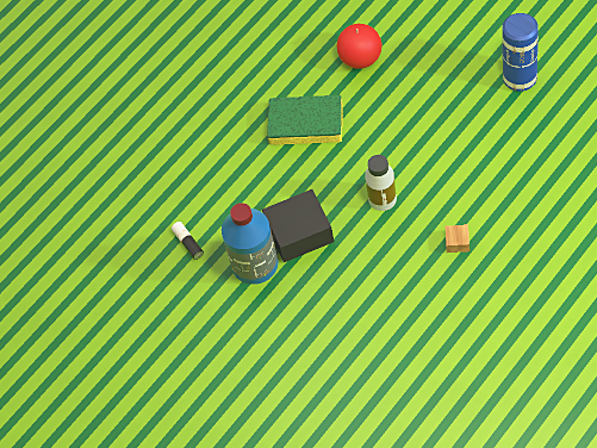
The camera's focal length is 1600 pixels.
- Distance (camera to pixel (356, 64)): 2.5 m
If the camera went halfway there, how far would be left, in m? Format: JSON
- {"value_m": 1.25}
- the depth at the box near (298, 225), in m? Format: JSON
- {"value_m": 2.34}
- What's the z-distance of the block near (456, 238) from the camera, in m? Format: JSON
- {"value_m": 2.33}
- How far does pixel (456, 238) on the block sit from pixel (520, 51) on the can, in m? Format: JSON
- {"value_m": 0.3}
